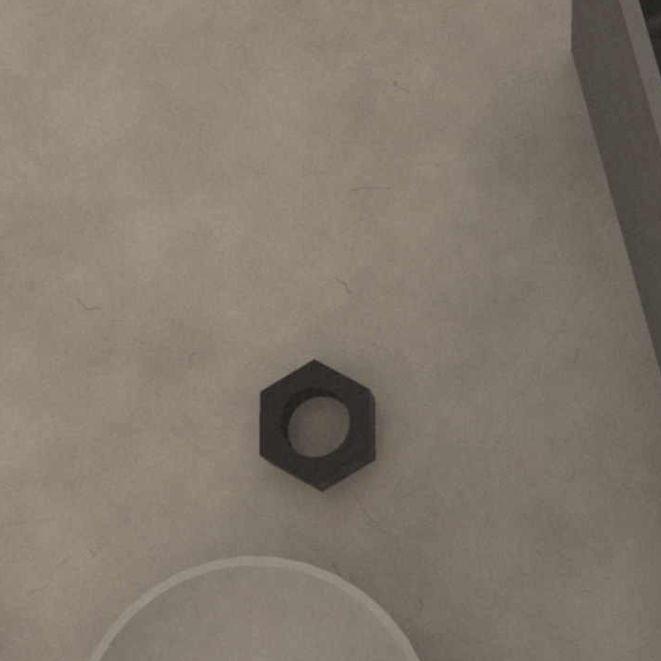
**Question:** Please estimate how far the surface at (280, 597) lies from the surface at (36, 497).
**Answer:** around 101 mm

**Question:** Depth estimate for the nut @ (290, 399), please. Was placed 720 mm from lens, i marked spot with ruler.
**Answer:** 720 mm

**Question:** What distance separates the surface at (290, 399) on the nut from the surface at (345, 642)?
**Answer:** around 94 mm

